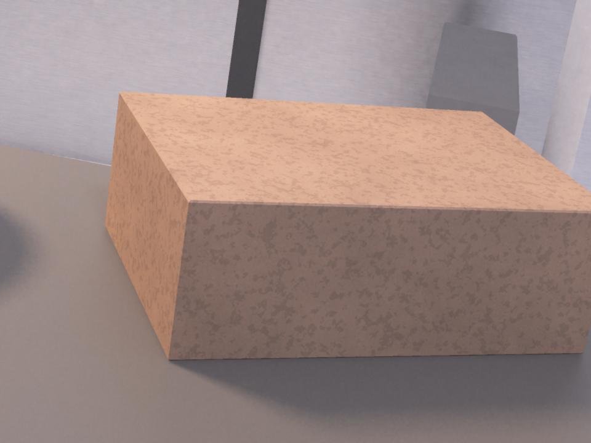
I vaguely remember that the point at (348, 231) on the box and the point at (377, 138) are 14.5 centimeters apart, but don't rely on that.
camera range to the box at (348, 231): 52.6 centimeters
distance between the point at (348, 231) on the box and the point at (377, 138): 9.6 centimeters
